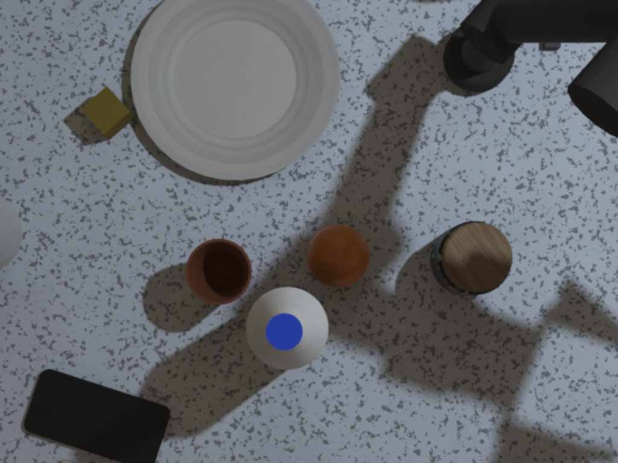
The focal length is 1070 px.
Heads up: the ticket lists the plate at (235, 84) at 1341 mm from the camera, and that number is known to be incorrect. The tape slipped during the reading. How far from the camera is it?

Roughly 1185 mm

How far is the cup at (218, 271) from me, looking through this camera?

Roughly 1172 mm

